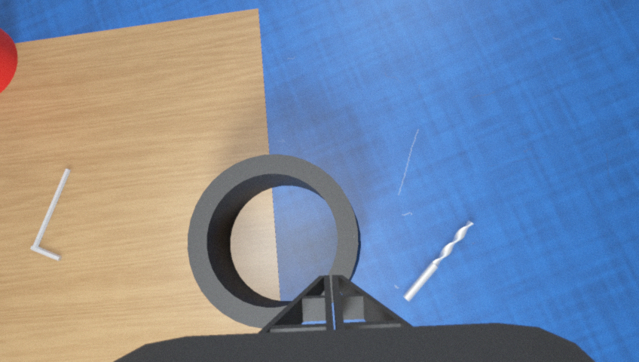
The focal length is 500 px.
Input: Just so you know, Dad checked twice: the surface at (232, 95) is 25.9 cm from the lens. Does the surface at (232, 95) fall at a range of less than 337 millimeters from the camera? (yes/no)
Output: yes
